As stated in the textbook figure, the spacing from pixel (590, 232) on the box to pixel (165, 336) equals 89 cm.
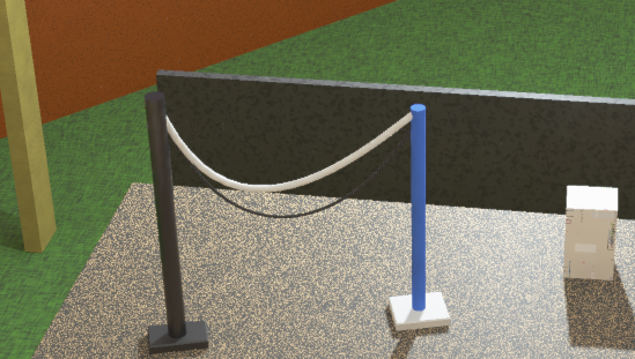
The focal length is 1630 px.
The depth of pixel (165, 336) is 324 cm.
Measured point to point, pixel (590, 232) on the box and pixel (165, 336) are 89 cm apart.
